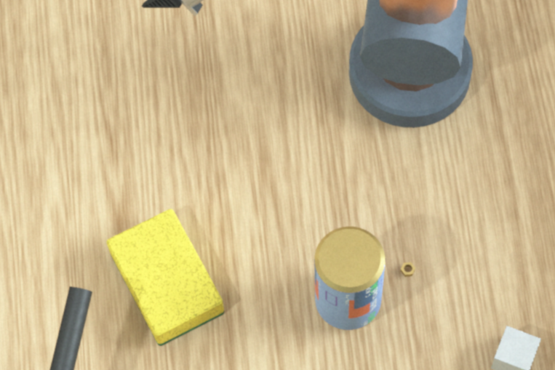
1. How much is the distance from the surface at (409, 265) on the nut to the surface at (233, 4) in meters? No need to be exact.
0.4 metres
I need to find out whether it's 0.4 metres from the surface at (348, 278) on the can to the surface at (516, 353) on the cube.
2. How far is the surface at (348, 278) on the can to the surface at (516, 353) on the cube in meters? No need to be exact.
0.2 metres
